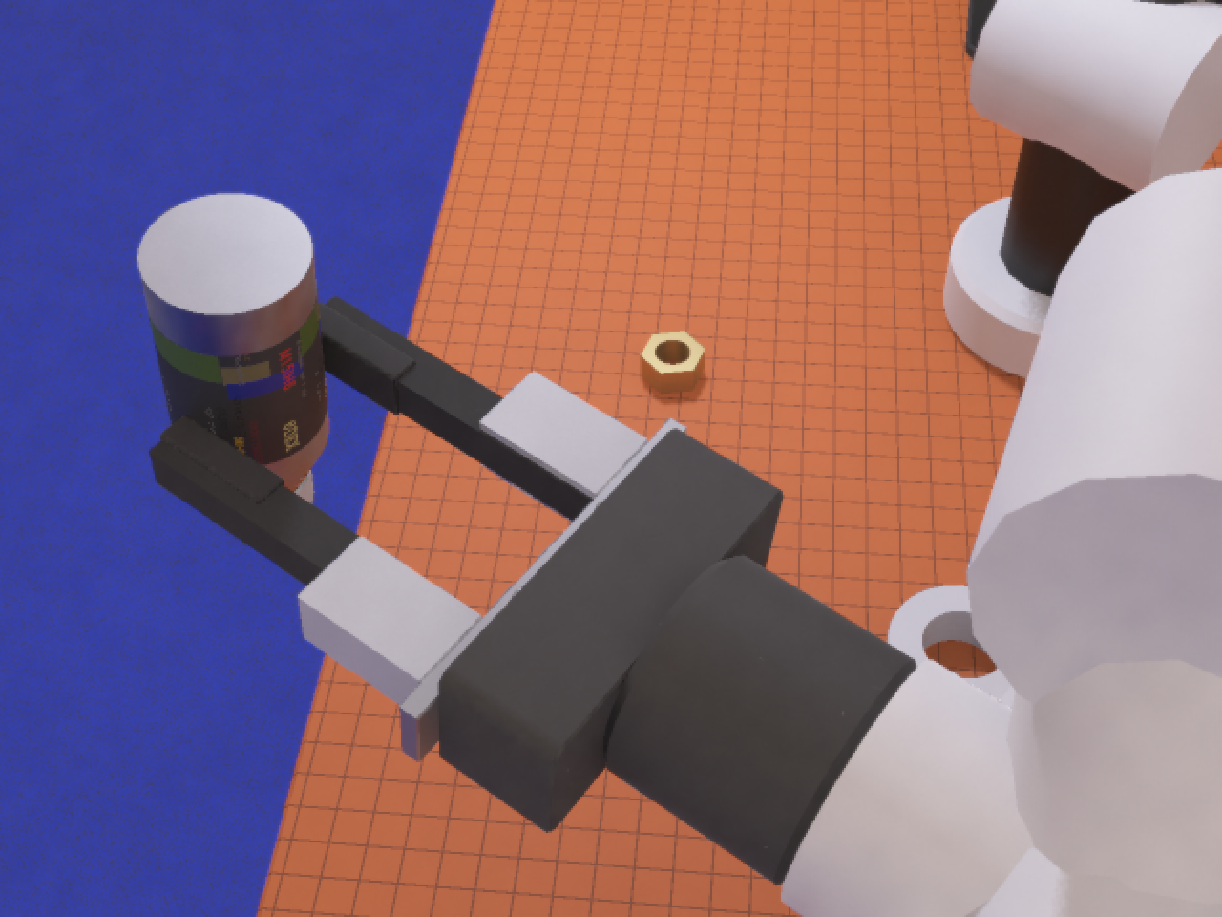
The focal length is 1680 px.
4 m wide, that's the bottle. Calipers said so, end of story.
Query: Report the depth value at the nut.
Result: 78cm
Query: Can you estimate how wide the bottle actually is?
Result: 4 m can't be right. It looks like about 4cm.
